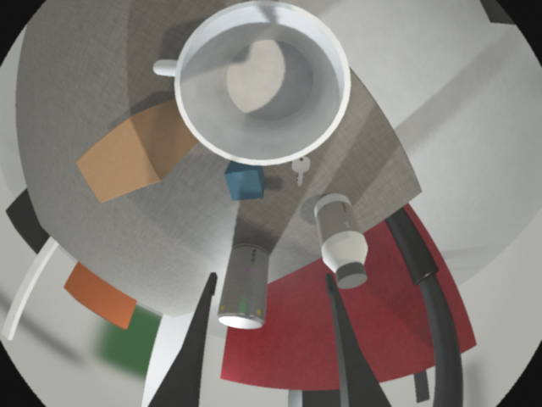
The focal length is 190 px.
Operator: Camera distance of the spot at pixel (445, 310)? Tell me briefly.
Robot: I'd say 24.9 cm.
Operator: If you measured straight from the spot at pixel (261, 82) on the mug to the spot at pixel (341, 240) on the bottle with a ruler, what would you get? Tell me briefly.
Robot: Somewhere around 16.7 cm.
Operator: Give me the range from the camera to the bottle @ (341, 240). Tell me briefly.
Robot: I'd estimate 17.1 cm.
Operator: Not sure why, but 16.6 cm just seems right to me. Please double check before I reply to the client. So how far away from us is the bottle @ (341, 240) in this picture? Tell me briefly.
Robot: The camera is 17.1 cm from the bottle @ (341, 240).
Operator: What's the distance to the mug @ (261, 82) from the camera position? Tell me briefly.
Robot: It's 14.9 cm away.
